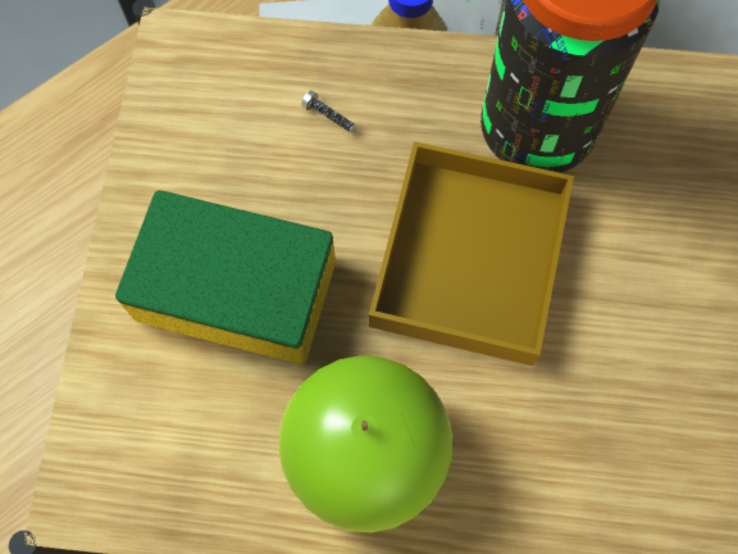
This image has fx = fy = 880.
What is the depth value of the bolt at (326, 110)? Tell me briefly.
Somewhere near 19.8 inches.

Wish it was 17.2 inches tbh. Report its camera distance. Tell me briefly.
The camera is 19.8 inches from the bolt at (326, 110).

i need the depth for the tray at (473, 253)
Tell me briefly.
I'd say 18.8 inches.

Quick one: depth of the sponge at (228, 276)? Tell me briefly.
17.2 inches, roughly.

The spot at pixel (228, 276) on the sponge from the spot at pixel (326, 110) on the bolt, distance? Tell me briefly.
About 4.9 inches.

